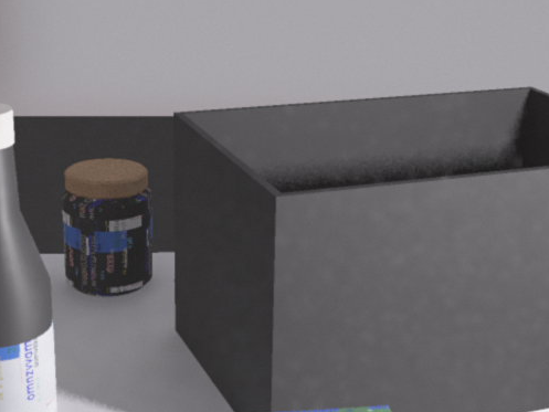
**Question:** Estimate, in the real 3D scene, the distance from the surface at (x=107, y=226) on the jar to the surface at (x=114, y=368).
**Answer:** about 13.7 centimeters

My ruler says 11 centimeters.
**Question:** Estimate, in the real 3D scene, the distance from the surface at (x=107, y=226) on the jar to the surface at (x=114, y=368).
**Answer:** 11 centimeters

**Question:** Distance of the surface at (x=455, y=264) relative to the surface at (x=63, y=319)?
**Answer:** about 26.8 centimeters

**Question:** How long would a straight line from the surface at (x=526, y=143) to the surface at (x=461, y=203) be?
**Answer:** about 21 centimeters

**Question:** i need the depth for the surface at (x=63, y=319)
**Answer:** about 71.1 centimeters

